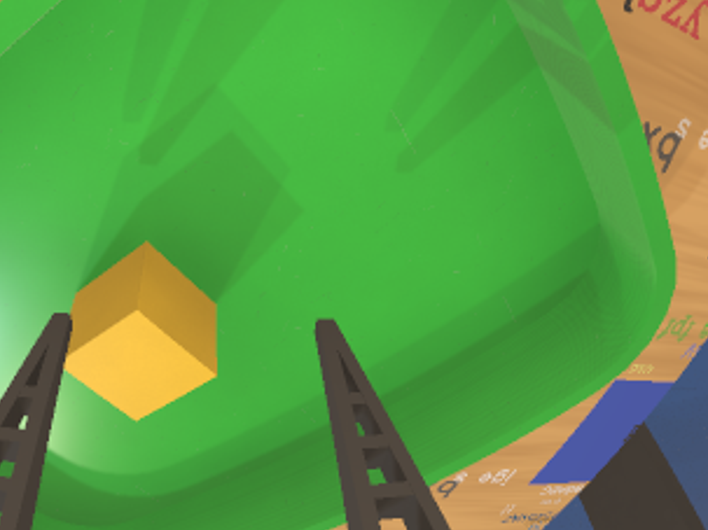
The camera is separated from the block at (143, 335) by 5.6 inches.
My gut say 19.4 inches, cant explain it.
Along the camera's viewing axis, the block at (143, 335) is 5.6 inches out.
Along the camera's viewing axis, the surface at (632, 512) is 65.1 inches out.
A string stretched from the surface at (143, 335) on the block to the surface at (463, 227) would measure 3.8 inches.
